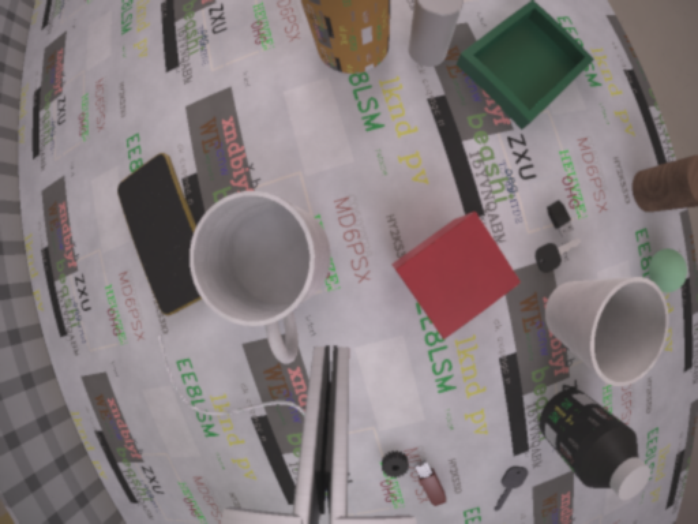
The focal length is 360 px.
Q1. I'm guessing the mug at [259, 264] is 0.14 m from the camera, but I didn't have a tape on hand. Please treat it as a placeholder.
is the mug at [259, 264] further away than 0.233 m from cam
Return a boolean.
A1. true

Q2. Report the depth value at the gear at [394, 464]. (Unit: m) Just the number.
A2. 0.287

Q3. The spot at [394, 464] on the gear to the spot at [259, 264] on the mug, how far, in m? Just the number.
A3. 0.218

